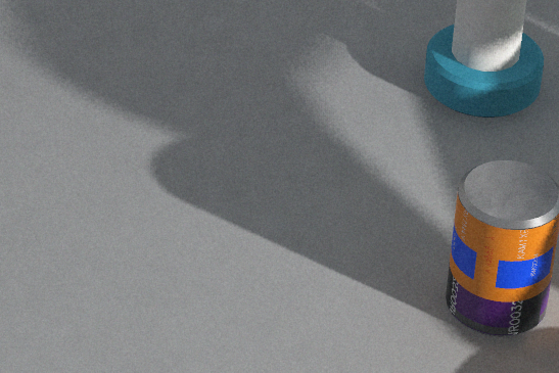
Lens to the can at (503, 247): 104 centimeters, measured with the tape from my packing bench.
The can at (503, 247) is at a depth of 104 centimeters.
